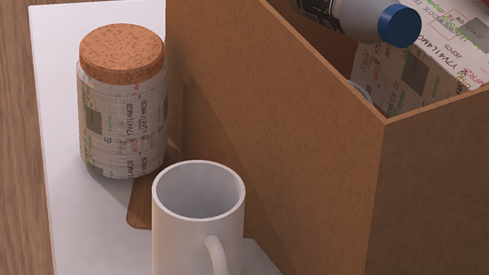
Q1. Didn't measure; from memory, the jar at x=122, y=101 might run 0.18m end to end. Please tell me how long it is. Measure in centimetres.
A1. About 12.9 cm

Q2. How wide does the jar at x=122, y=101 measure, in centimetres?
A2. About 7.3 cm

